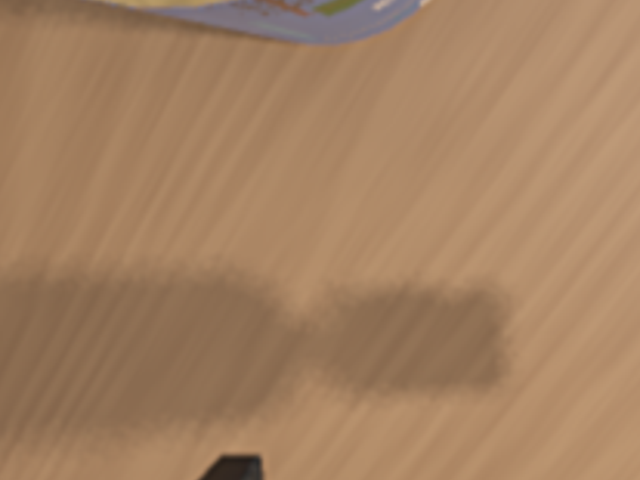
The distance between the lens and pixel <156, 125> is 20.8 cm.
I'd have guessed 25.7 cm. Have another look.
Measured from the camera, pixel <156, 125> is 20.8 cm away.
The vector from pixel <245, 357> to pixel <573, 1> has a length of 12.5 cm.
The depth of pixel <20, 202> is 21.9 cm.
